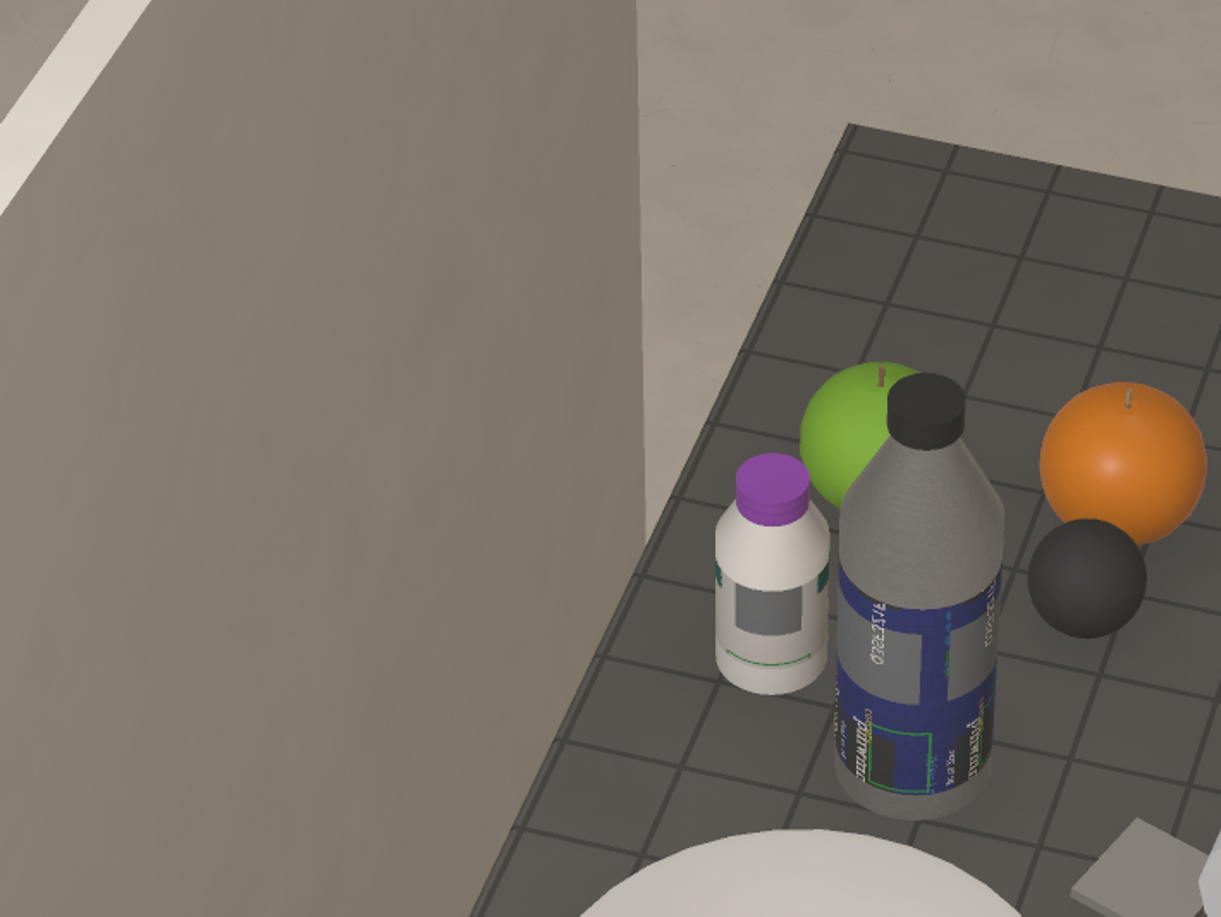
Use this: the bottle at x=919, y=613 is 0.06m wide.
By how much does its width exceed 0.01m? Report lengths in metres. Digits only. 0.05
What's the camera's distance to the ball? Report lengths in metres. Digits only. 1.77
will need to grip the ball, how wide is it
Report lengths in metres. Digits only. 0.05
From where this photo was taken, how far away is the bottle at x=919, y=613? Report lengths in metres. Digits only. 1.65
